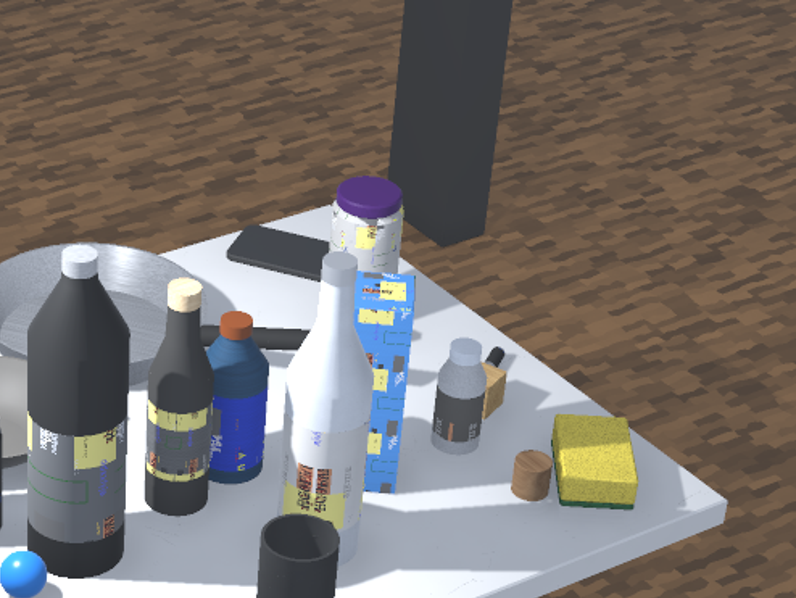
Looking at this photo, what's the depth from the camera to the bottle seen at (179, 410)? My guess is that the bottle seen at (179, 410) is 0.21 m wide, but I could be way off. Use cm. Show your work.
Actual size ≈ 5.8 cm
Edges: (147, 395), (211, 398)
Size in the image = √((211 - 147)² + (398 - 395)²) = 64 px
Focal length ≈ 2380 px
Distance from the camera = focal length · actual size / size in the image = 2380 · 5.8 / 64 = 215.7 cm
